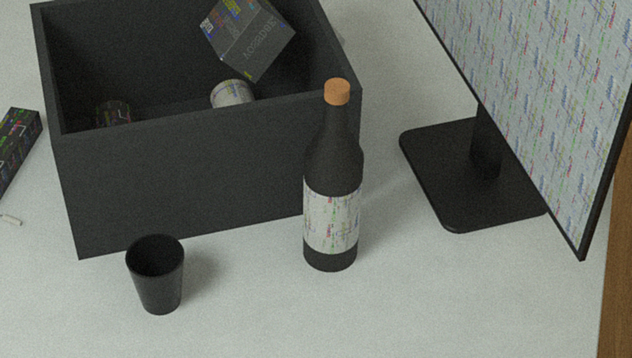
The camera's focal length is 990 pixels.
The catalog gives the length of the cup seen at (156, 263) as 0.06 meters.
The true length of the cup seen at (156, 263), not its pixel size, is 0.06 meters.
